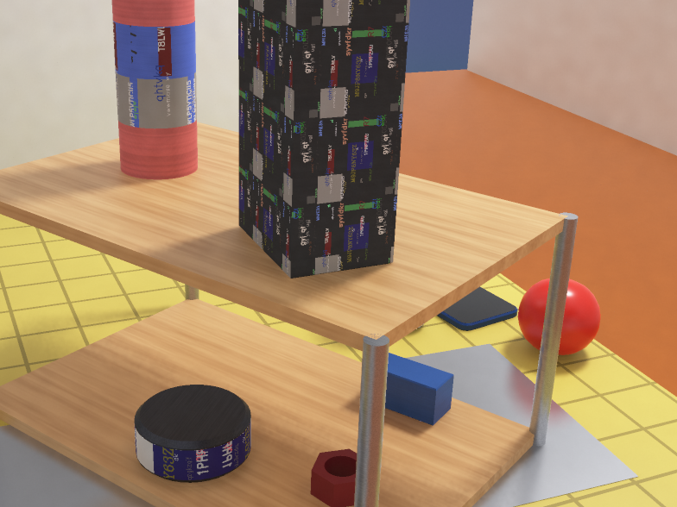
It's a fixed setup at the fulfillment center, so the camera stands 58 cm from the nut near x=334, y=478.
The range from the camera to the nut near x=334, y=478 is 58 cm.
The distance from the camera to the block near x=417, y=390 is 67 cm.
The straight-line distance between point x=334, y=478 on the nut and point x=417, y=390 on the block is 11 cm.
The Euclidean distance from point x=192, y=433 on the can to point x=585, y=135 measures 374 cm.
